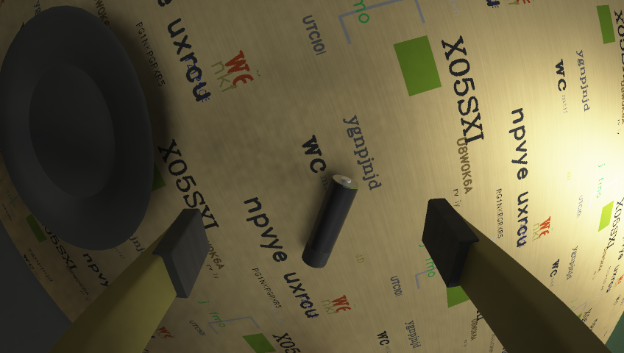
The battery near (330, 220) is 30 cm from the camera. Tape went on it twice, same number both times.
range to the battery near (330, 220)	30 cm
